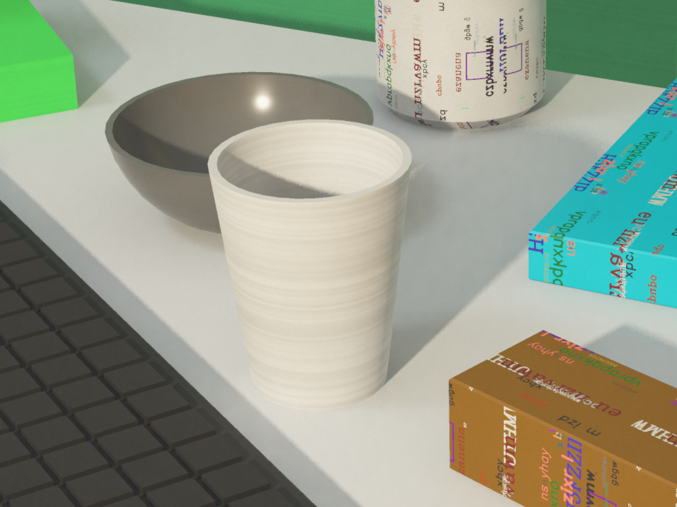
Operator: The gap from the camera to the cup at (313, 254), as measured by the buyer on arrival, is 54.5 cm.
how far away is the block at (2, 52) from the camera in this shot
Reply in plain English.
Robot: The depth is 76.7 cm.
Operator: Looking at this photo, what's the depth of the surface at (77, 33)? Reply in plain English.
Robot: That's 84.4 cm.
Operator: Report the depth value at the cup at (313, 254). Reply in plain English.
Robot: According to the information above, 54.5 cm.
